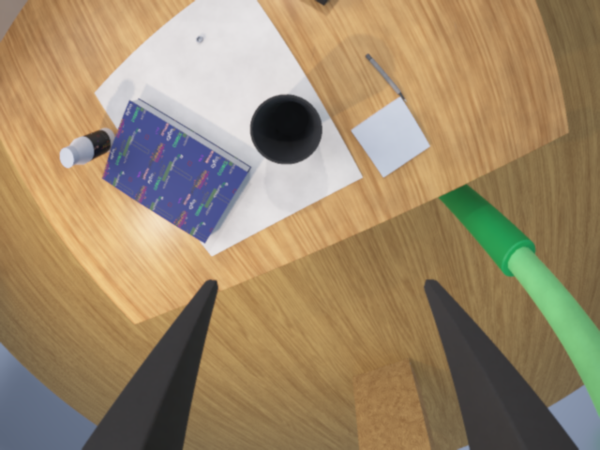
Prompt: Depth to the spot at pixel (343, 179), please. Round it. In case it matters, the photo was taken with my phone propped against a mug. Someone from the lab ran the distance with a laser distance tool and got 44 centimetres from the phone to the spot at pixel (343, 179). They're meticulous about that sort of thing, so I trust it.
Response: That's 44 centimetres.

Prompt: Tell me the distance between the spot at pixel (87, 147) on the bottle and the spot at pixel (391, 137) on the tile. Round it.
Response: I get 45 centimetres.

